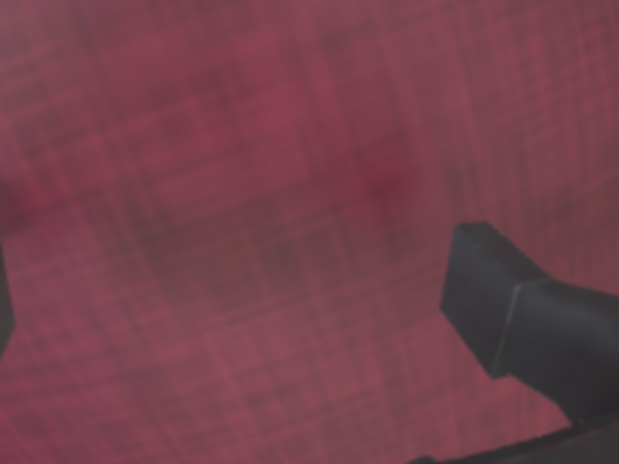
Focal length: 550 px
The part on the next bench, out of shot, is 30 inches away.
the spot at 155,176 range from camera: 5.1 inches.
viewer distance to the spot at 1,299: 4.1 inches.
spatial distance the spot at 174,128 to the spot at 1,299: 2.2 inches.
